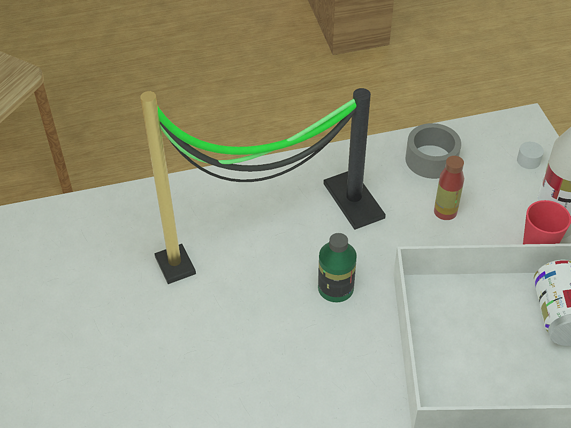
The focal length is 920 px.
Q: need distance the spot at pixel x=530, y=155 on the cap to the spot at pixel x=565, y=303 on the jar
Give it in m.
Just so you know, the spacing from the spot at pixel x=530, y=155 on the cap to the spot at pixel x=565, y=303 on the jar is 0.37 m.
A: 0.37 m
